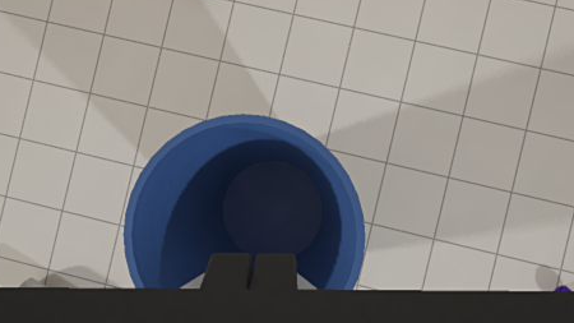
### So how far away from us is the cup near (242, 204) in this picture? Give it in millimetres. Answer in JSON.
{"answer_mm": 304}

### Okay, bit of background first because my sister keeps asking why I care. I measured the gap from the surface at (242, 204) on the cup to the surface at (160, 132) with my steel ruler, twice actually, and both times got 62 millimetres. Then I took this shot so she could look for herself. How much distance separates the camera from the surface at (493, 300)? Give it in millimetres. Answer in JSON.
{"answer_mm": 71}

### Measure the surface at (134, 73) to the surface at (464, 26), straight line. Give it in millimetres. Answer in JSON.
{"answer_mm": 183}

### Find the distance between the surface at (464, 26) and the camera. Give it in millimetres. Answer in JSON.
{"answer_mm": 301}

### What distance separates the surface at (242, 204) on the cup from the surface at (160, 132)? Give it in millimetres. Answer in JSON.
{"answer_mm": 62}

